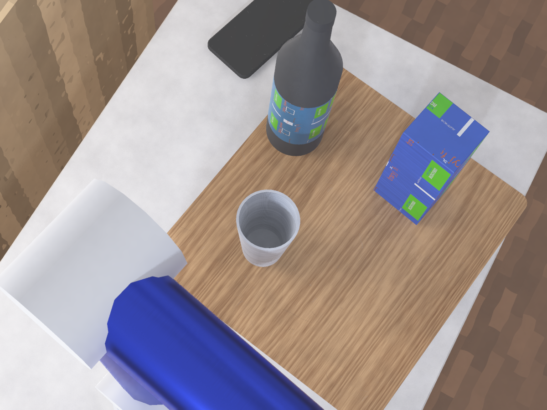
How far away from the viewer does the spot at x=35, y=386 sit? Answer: approx. 108.8 cm
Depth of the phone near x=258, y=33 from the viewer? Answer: approx. 124.9 cm
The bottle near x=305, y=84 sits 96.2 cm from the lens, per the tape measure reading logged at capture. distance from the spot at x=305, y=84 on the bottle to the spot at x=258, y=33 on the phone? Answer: approx. 24.3 cm
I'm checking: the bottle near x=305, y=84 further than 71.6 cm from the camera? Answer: yes
